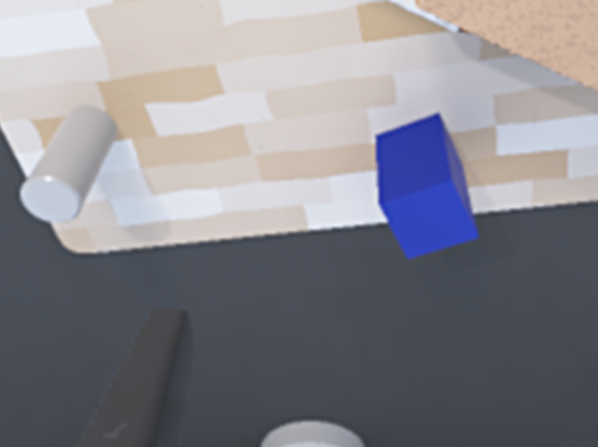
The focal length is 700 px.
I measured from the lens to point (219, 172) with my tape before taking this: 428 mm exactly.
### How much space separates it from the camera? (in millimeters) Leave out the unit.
428

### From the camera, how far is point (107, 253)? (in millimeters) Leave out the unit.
483

